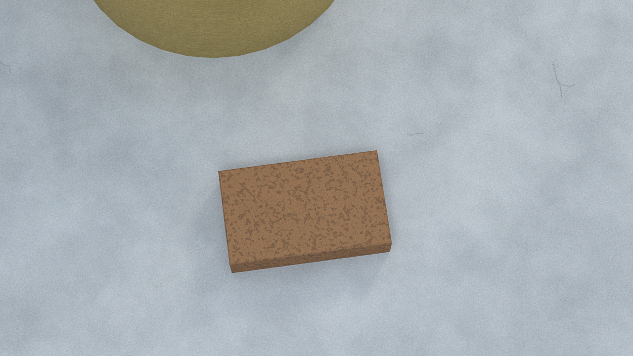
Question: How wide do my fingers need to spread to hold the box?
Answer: About 6.2 centimetres.

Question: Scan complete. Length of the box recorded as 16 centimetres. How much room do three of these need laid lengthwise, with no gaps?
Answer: 48 centimetres.

